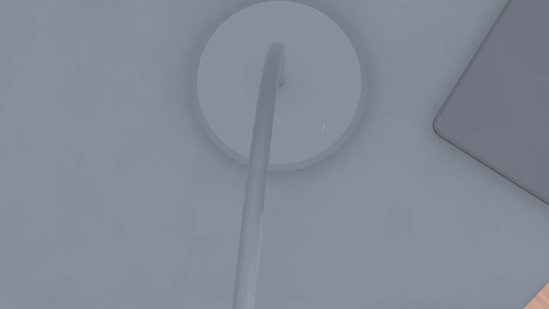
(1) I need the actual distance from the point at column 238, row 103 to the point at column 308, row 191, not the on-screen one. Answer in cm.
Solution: 7.9 centimetres
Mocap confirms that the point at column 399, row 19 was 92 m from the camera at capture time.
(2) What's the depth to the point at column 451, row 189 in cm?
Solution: 91.4 centimetres
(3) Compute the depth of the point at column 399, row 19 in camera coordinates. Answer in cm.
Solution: Roughly 92.3 centimetres. The 92 m figure must have the wrong number or unit.
